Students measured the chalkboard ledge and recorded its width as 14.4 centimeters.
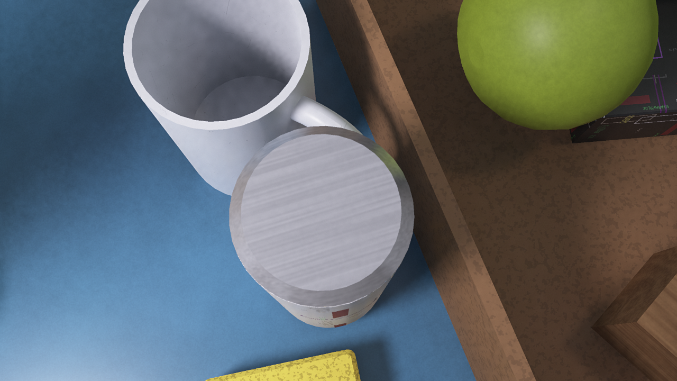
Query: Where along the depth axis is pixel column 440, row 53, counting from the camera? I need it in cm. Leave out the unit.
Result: 33.7
